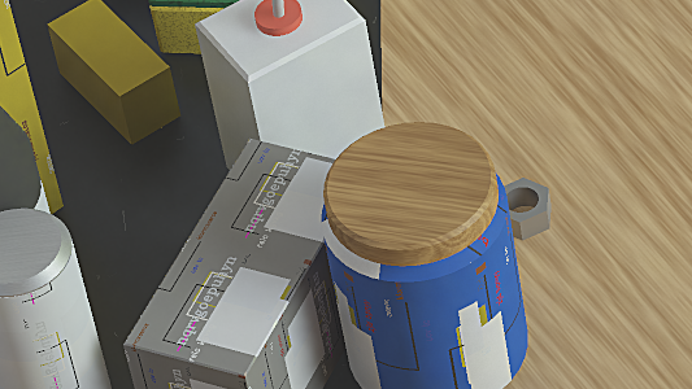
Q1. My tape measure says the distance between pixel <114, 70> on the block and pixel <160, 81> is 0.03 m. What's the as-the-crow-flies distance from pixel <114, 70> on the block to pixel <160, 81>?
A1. 0.03 m

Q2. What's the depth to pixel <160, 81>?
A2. 2.69 m

